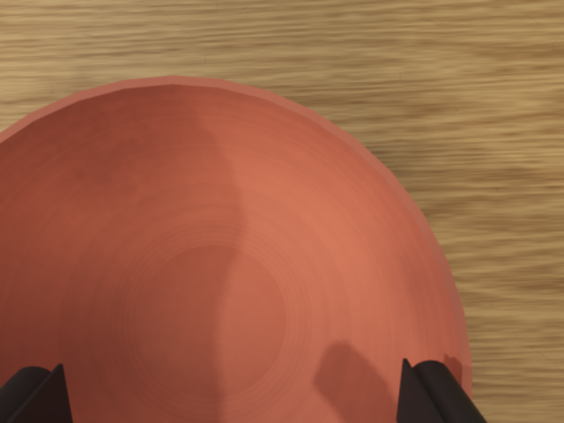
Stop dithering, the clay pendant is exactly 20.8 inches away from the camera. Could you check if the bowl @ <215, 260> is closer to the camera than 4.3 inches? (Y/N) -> N.
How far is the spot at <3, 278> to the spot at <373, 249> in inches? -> 5.8 inches.
